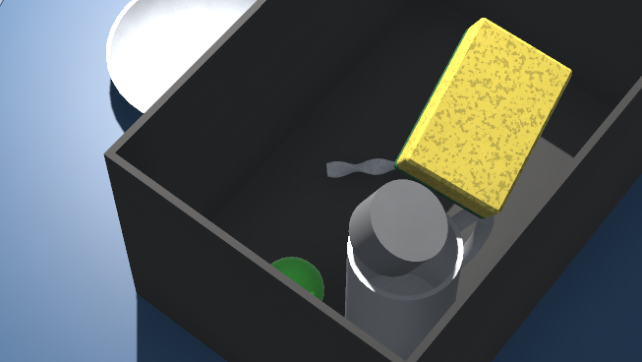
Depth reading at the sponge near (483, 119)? Somewhere near 0.885m.
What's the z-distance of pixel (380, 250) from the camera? I'd estimate 0.855m.
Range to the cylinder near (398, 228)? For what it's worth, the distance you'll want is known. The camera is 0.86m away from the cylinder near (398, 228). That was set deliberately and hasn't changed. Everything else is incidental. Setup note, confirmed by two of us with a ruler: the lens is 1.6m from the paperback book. 0.86m, as you mentioned.
